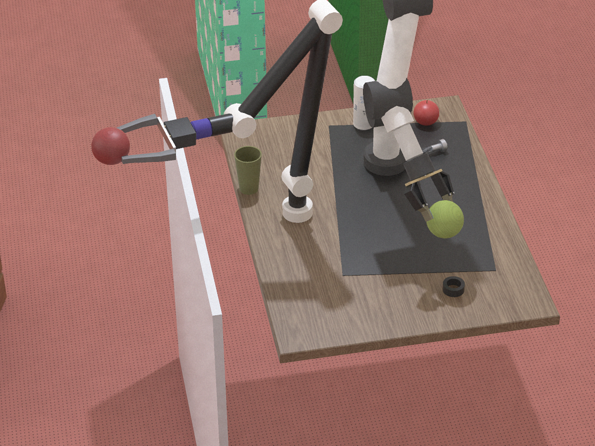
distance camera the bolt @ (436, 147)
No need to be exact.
~409cm.
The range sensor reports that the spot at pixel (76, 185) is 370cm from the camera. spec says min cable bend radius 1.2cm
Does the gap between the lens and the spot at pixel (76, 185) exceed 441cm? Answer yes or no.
No.
